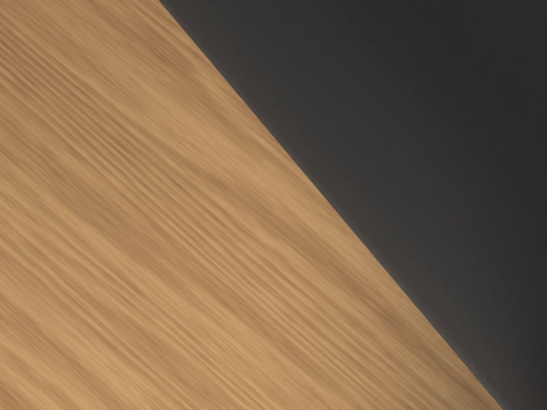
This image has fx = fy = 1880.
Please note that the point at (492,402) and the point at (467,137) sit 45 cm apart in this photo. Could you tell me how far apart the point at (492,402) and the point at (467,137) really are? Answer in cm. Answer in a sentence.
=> I get 45 cm.
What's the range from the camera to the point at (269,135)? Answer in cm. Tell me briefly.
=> 74.7 cm from the camera.
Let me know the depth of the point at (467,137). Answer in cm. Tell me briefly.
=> Depth: 25 cm.
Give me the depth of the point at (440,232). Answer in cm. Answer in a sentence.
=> The camera is 25.2 cm from the point at (440,232).
